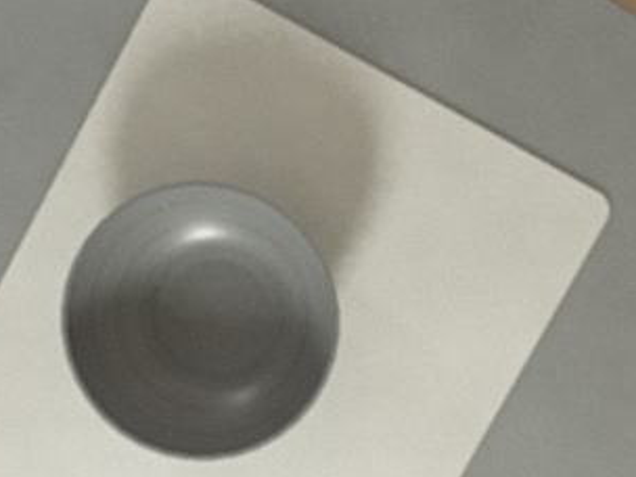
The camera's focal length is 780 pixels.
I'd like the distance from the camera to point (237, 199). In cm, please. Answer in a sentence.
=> The camera is separated from point (237, 199) by 45.6 centimeters.
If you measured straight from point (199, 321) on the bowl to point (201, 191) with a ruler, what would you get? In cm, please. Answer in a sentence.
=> The direct distance between point (199, 321) on the bowl and point (201, 191) works out to 8.8 centimeters.
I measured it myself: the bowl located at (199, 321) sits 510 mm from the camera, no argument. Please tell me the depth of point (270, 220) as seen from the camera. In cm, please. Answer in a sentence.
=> The depth of point (270, 220) is 47.6 centimeters.
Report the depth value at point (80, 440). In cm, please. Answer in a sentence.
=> Seen from the camera, point (80, 440) lies at a depth of 52.7 centimeters.
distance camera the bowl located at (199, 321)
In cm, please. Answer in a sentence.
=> The z-distance from the camera to the bowl located at (199, 321) is 51 centimeters.
